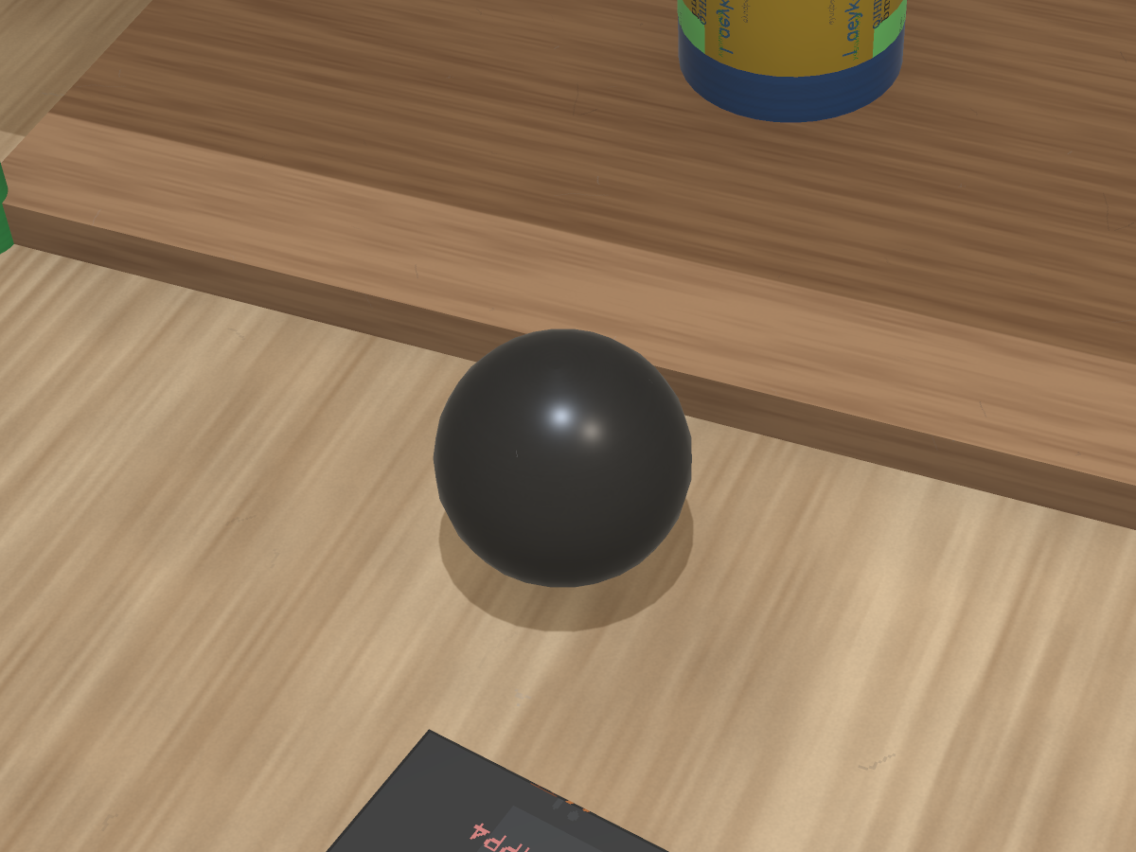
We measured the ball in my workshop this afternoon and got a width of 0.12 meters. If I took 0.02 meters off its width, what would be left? Going by the figure you gave, it's 0.1 meters.
